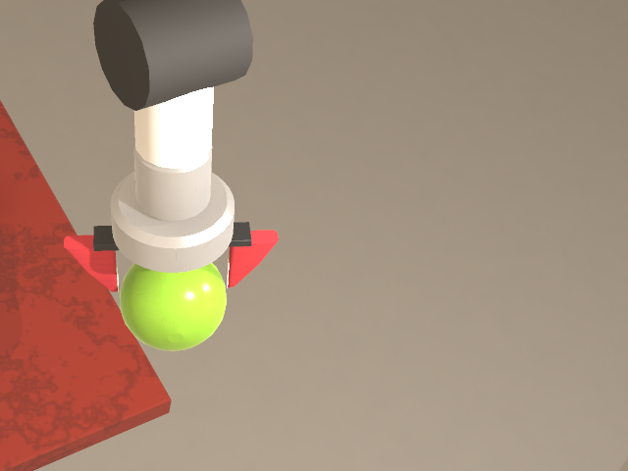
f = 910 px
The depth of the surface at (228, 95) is 2407 millimeters.
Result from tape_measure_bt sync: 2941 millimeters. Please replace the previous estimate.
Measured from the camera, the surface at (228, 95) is 2941 millimeters away.
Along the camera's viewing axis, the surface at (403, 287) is 2576 millimeters out.
